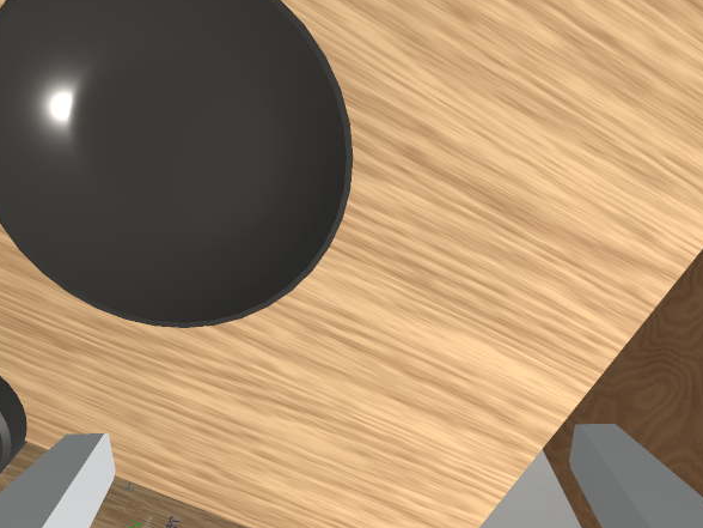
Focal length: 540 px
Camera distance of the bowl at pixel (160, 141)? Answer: ~274 millimetres
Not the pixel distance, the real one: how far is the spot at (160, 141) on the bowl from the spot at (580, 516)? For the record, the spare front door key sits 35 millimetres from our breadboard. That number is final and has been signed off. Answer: ~597 millimetres
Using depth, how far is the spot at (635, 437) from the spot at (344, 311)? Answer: ~448 millimetres
